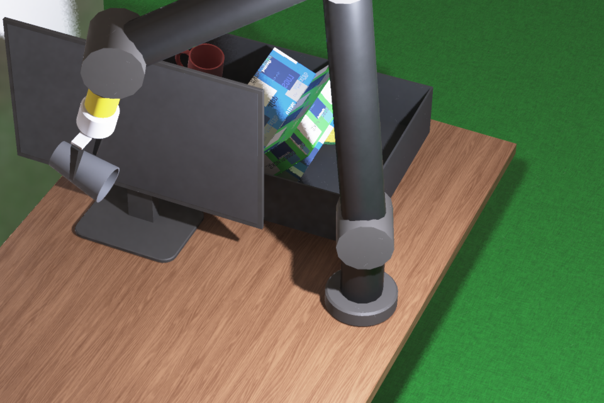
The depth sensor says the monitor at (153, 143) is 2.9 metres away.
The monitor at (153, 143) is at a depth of 2.9 metres.
